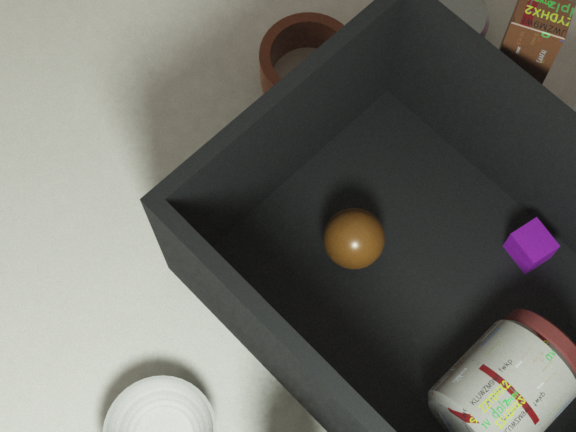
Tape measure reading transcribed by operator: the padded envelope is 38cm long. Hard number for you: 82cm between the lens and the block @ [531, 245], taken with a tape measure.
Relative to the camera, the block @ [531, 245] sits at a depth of 82cm.
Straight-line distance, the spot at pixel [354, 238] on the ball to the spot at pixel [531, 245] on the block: 16cm.
